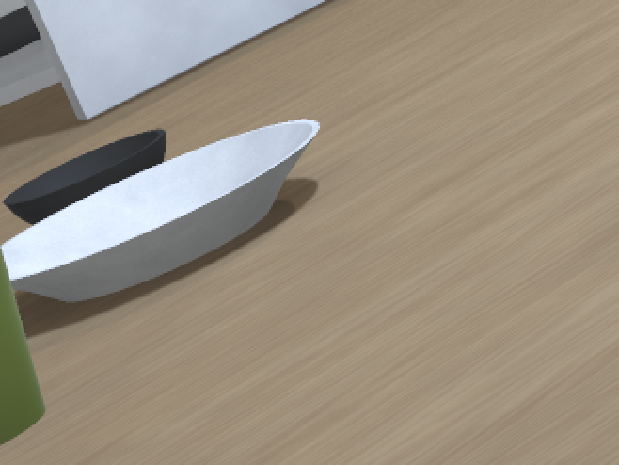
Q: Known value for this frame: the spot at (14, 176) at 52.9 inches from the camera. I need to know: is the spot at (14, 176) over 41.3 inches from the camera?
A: yes
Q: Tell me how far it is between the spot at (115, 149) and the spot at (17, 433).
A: I get 12.7 inches.
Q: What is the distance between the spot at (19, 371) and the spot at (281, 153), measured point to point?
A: I get 8 inches.
